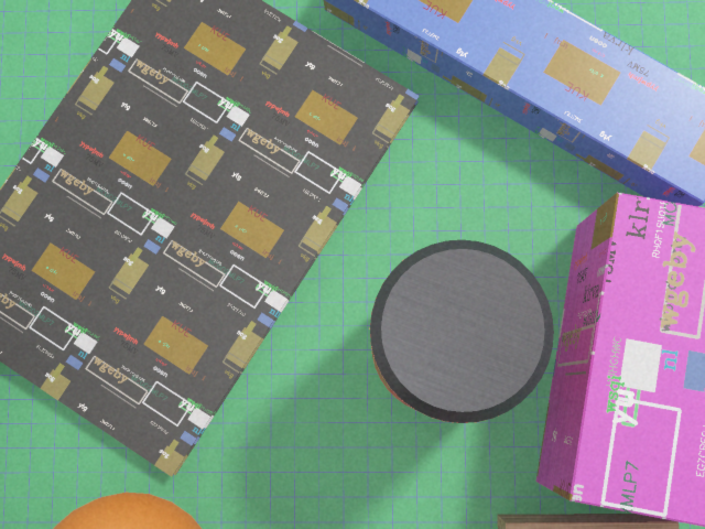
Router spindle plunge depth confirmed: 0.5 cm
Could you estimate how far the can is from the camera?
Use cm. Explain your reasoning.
True size ≈ 6.5 cm
Edges: (370, 331), (553, 331)
Apparent size = 553 − 370 = 183 px
Focal length ≈ 940 px
Depth = focal length × true size / apparent size = 940 × 6.5 / 183 = 33.4 cm
